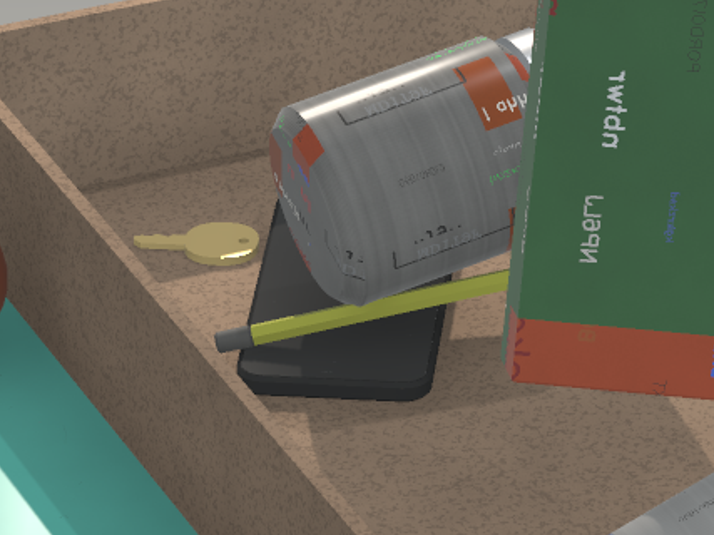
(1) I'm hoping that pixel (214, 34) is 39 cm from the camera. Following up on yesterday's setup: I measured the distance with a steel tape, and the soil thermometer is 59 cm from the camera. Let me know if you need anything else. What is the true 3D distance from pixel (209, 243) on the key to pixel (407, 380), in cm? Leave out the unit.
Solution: 13
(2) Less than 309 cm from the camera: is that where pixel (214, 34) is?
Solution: yes
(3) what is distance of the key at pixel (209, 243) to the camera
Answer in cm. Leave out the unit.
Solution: 210
